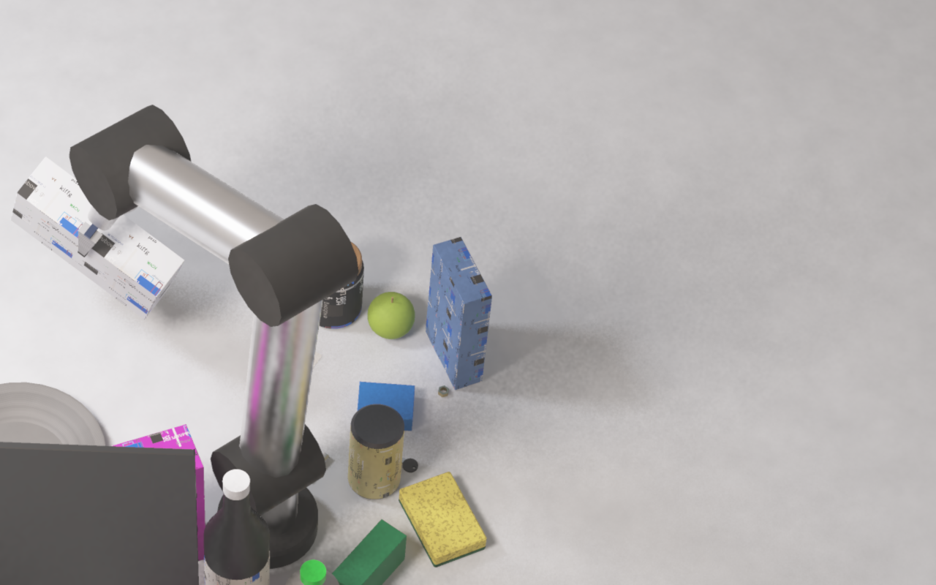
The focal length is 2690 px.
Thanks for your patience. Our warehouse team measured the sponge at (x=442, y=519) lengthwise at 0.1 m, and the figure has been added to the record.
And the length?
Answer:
0.1 m
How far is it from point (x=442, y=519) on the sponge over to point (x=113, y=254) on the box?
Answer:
0.46 m
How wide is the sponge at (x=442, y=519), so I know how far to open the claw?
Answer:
0.07 m
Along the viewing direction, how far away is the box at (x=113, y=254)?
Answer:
2.91 m
